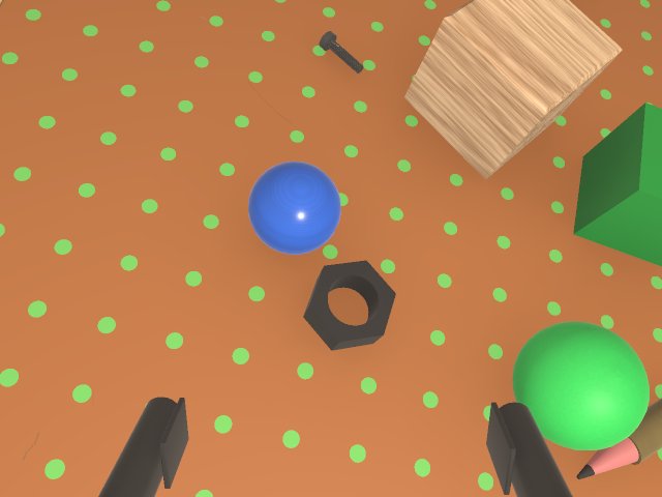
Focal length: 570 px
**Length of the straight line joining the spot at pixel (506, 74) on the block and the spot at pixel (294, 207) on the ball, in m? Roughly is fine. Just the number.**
0.08

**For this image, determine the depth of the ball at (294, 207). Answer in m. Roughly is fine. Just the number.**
0.17

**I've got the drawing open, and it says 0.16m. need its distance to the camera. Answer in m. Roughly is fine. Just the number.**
0.16

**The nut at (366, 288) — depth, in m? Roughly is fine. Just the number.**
0.18

